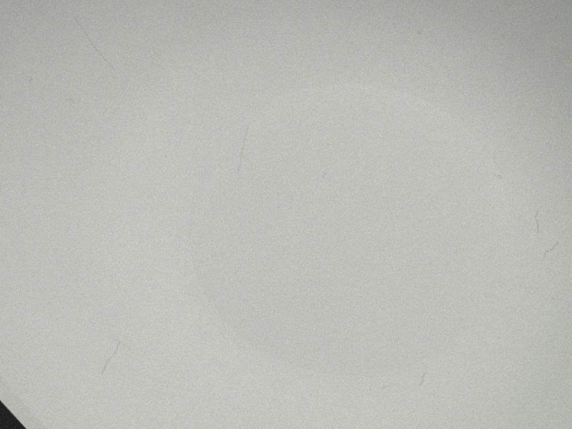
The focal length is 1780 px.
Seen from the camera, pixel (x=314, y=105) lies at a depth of 42.9 cm.
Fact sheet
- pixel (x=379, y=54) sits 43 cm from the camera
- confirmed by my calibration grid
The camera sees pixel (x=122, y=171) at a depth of 41.4 cm.
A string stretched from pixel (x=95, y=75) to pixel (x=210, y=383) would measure 7.8 cm.
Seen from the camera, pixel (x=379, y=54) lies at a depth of 43 cm.
